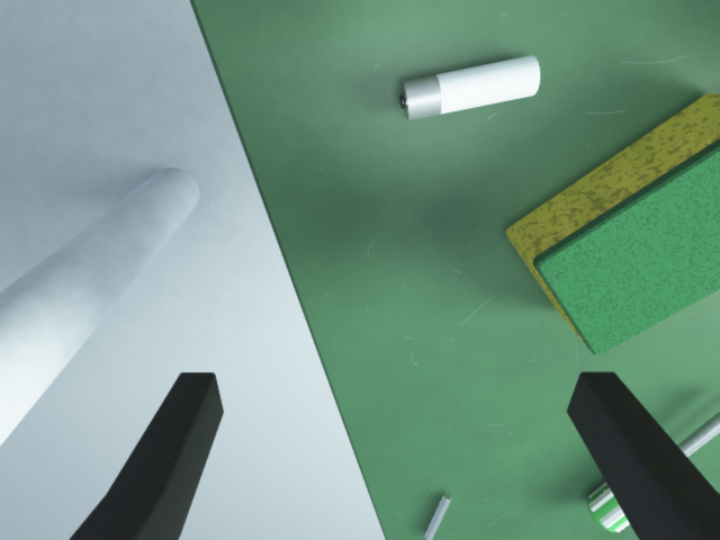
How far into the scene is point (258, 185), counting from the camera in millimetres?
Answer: 181 mm.
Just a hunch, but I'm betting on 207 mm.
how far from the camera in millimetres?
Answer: 181 mm.
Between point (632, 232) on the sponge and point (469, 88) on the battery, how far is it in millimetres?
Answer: 84 mm.
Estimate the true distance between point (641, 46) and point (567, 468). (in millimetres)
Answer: 265 mm.
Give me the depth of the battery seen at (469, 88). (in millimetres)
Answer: 153 mm.
